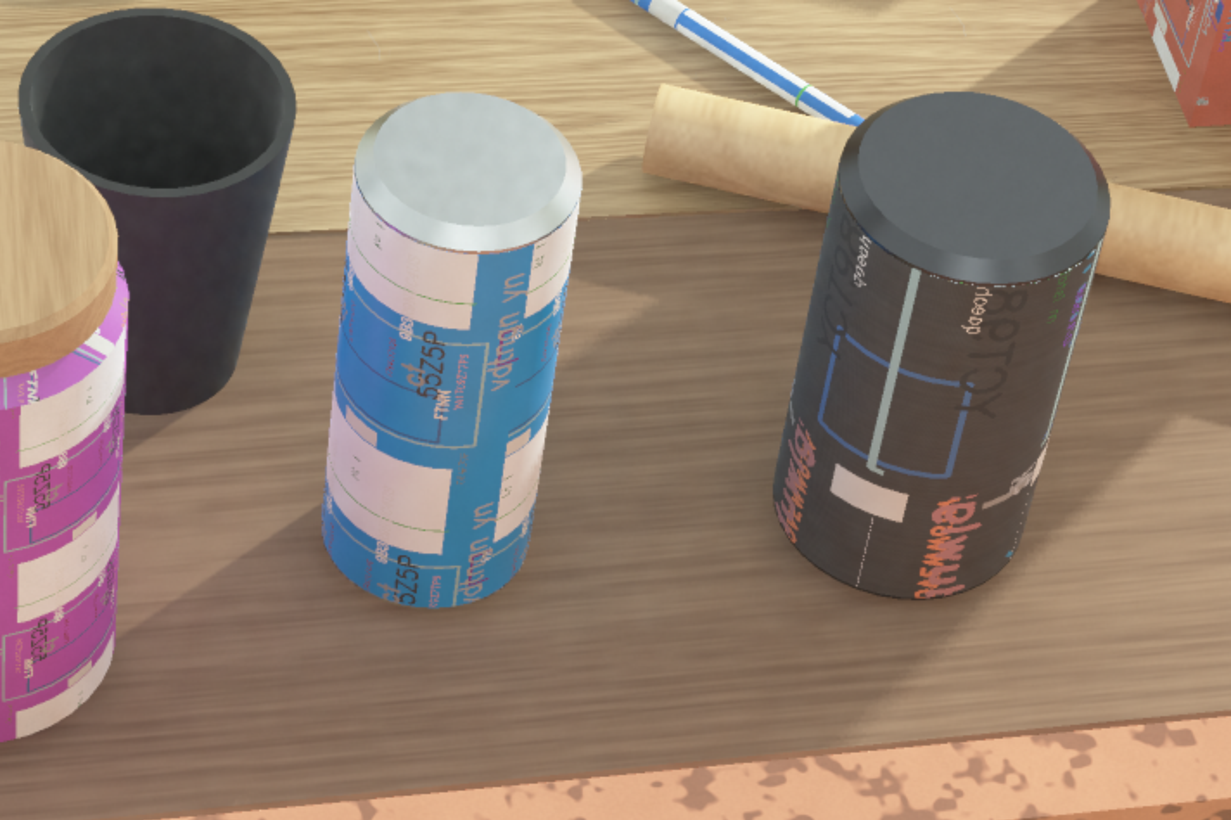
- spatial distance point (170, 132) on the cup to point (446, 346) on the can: 0.14 m
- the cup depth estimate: 1.11 m
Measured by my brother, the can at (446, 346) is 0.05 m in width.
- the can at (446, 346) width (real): 0.05 m
